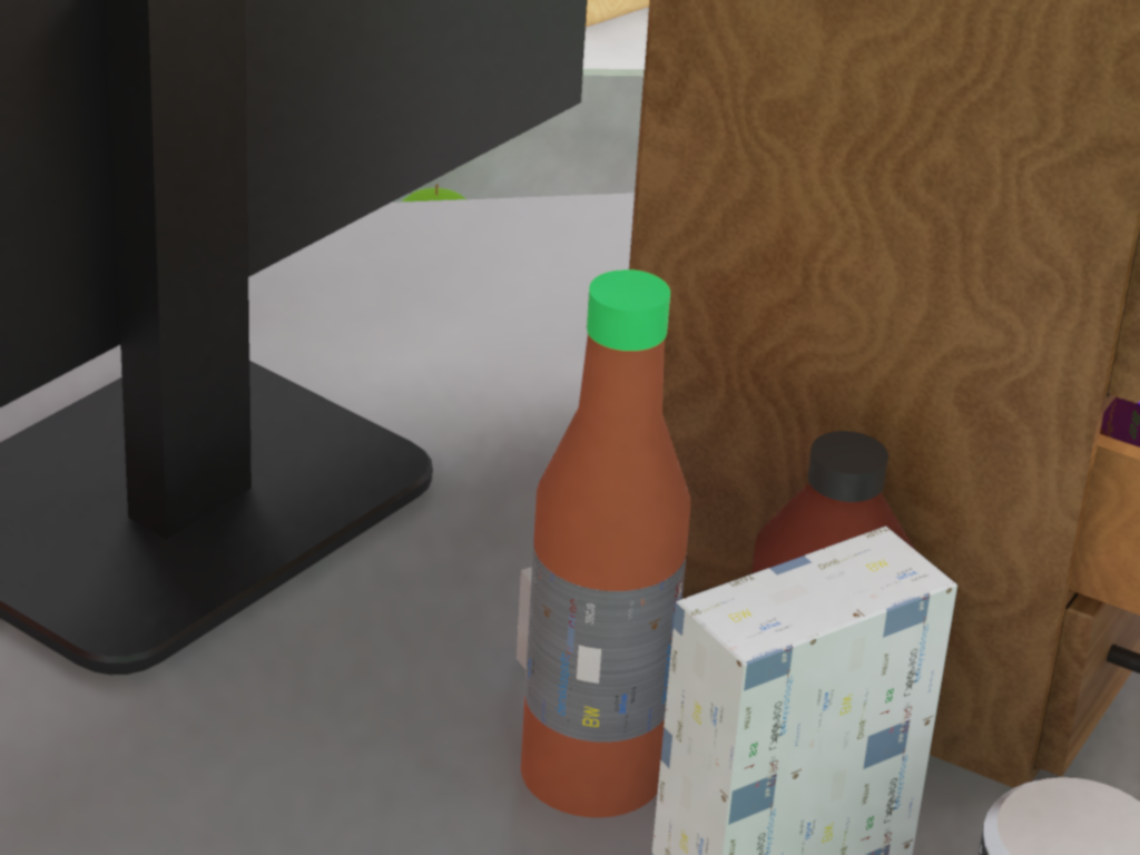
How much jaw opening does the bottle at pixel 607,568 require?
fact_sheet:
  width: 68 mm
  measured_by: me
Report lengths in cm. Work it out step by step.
Actual span = 6.8 cm (from the question)
No estimate is needed, so the answer is 6.8 cm.
